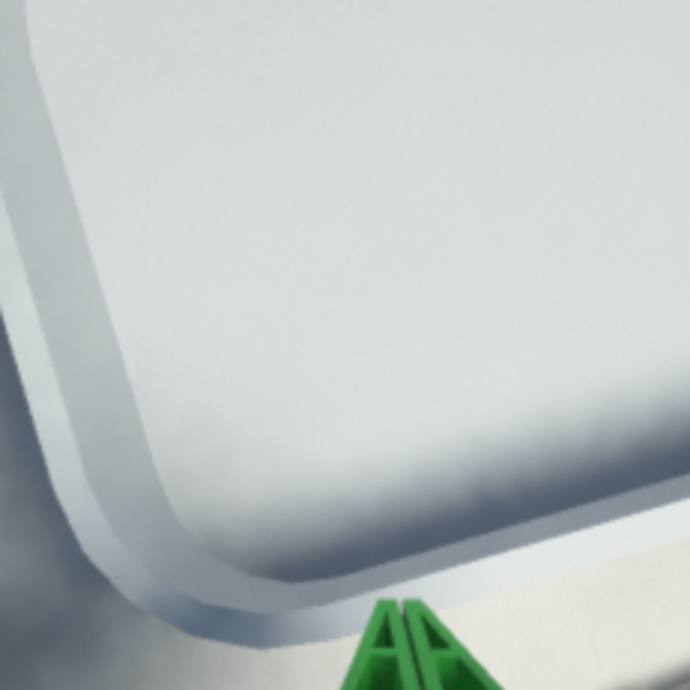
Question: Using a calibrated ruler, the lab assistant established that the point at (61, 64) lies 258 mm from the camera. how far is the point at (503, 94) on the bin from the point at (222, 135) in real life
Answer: approx. 64 mm

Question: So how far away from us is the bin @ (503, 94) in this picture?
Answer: approx. 253 mm

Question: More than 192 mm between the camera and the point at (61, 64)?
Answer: yes

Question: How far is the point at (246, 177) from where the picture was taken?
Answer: approx. 252 mm

